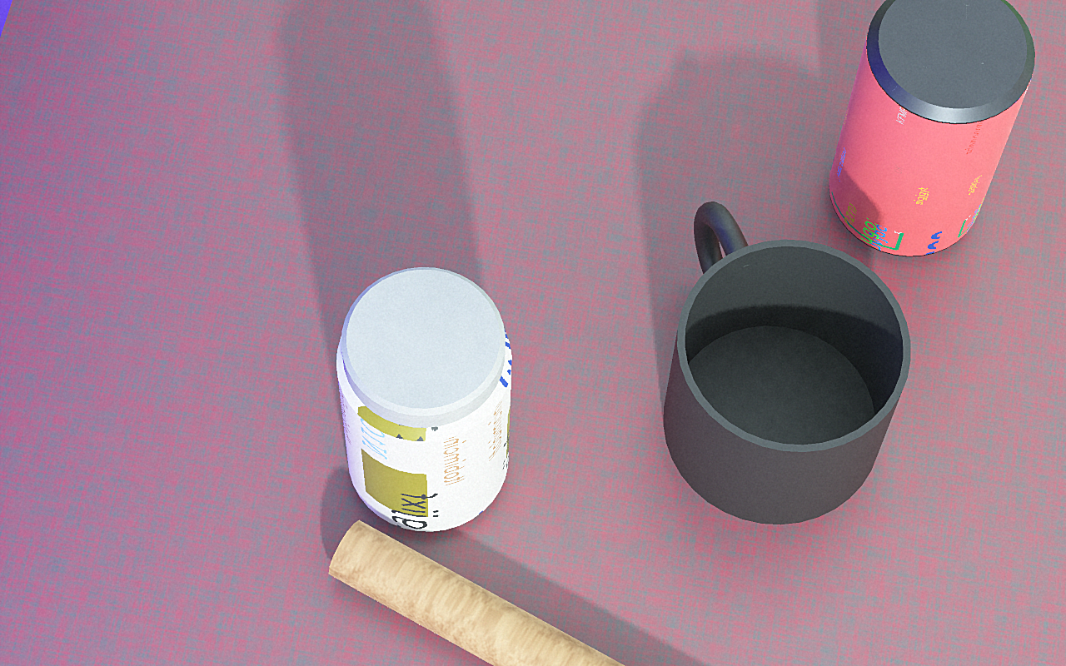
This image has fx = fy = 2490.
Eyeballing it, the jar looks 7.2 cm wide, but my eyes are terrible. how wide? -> 6.3 cm
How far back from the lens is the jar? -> 90.2 cm
